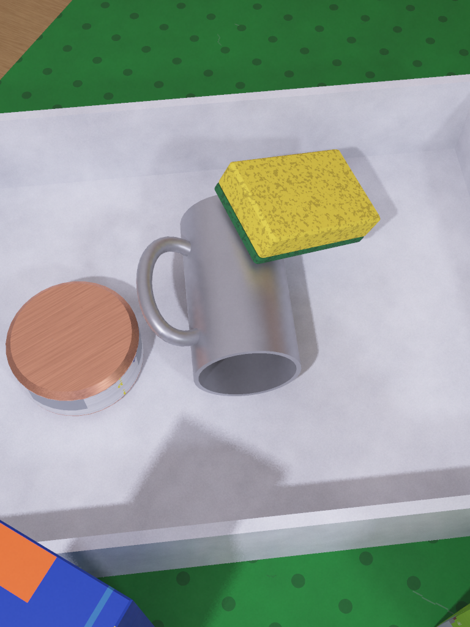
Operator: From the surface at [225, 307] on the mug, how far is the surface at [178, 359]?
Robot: Estimated: 7.3 centimeters.
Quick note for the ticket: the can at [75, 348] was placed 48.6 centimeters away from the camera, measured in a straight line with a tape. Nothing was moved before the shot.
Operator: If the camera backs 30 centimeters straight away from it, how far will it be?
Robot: It works out to 78.6 centimeters.
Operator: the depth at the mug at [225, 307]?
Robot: 46.5 centimeters.
